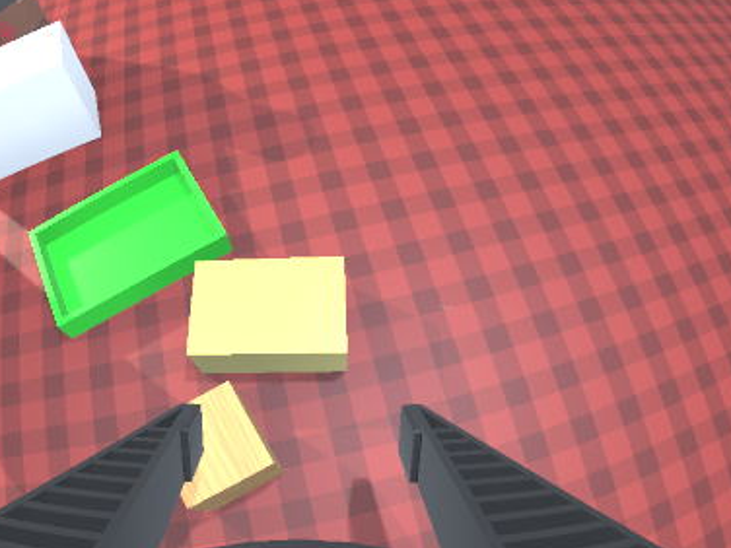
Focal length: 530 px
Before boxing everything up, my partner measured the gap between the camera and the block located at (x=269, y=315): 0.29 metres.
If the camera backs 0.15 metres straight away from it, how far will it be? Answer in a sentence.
That comes to 0.44 metres.
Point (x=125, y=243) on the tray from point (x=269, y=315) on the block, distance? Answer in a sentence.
It comes to 0.134 metres.
